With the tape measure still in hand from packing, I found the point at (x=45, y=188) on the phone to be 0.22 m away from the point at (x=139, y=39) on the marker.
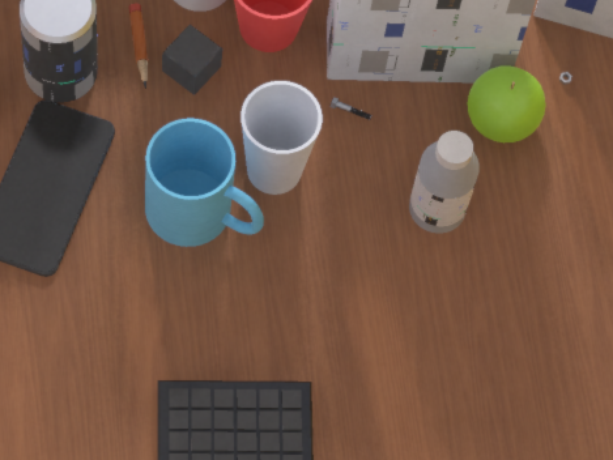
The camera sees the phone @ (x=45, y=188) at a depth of 2.75 m.
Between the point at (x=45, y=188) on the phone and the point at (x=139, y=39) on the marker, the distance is 0.22 m.
